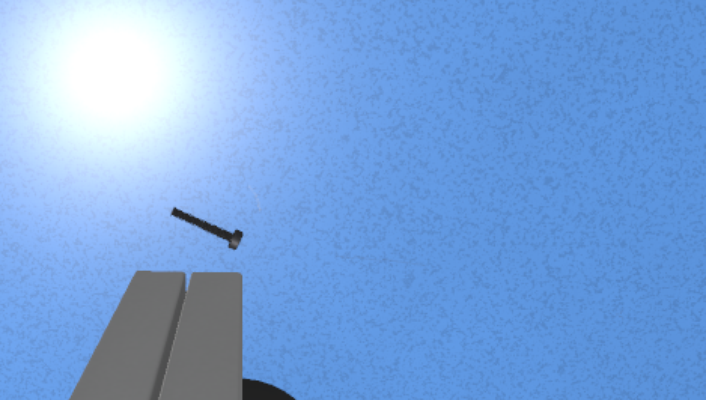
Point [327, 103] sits 0.197m from the camera.
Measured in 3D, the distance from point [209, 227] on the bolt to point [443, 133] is 0.071m.
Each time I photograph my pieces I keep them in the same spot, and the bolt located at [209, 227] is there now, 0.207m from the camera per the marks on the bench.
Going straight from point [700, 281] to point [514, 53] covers 0.093m.
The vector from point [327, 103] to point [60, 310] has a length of 0.104m.
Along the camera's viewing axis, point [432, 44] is 0.197m out.
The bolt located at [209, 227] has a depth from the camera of 0.207m.
